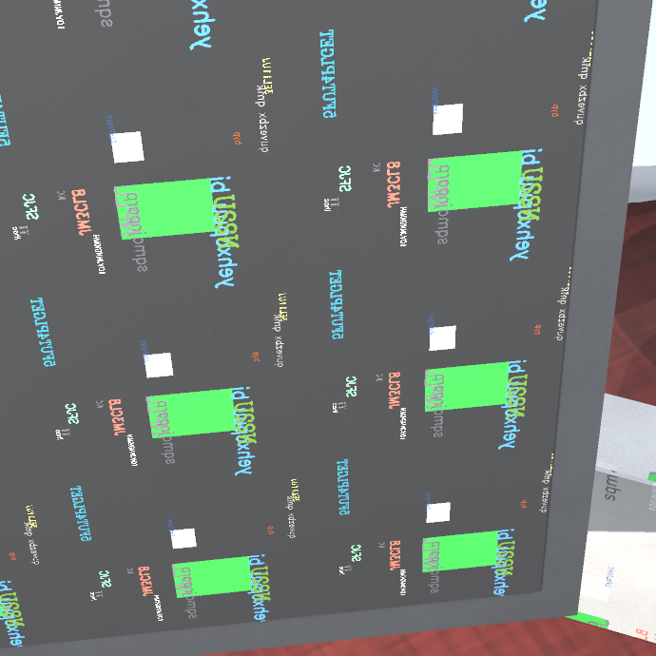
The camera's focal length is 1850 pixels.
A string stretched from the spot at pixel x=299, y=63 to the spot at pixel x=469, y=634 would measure 280 mm.
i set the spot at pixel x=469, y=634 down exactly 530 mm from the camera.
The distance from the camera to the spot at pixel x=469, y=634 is 530 mm.
